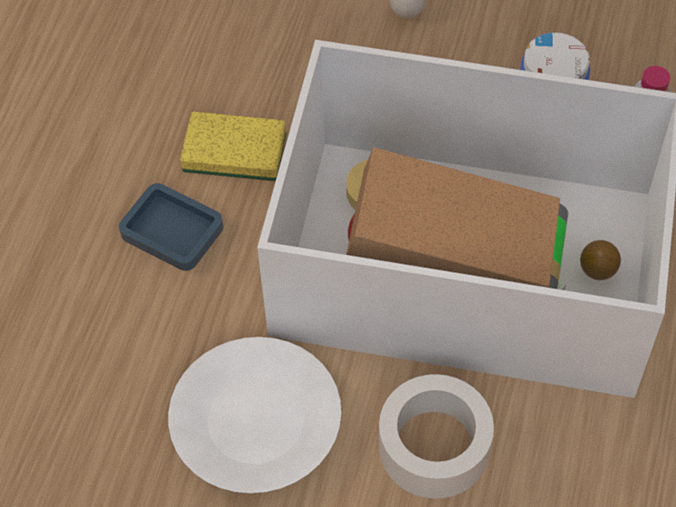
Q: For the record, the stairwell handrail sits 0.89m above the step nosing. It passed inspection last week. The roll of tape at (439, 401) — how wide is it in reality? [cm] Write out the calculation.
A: Distance: about 134.6 cm
Opposite edges: (379, 436), (492, 436)
Size in pixels = 492 - 379 = 113 px
Focal length: about 1410 px
True size = distance * size in pixels / focal length = 134.6 * 113 / 1410 = 10.8 cm
